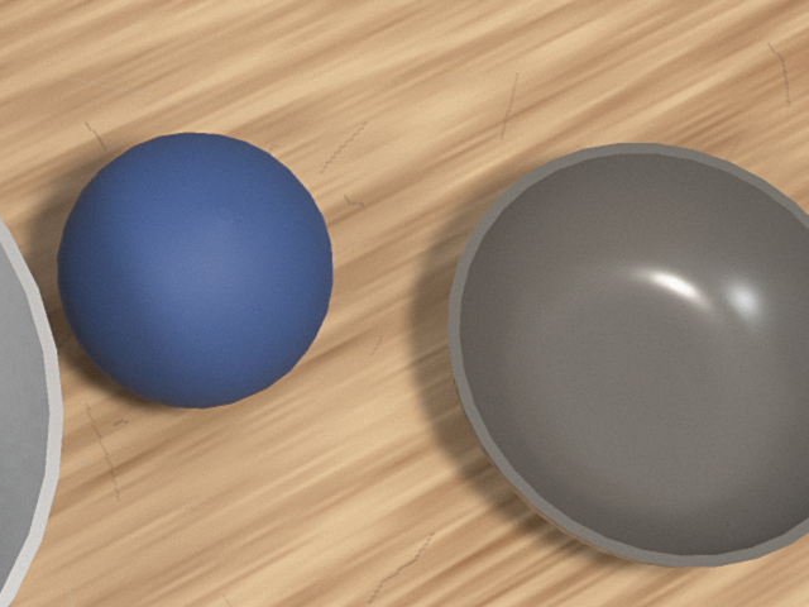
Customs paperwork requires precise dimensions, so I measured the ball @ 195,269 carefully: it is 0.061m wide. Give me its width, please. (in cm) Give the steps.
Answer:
Physical span = 6.1 cm (given)
So the width is 6.1 cm.
